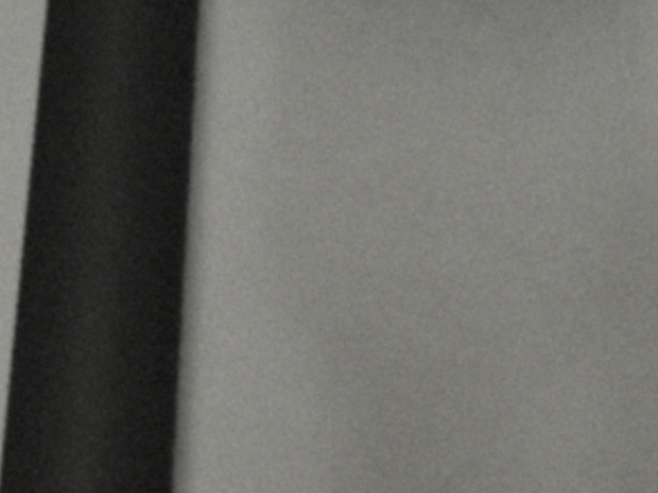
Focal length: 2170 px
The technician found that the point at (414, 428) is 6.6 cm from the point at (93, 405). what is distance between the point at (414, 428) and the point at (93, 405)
6.6 cm
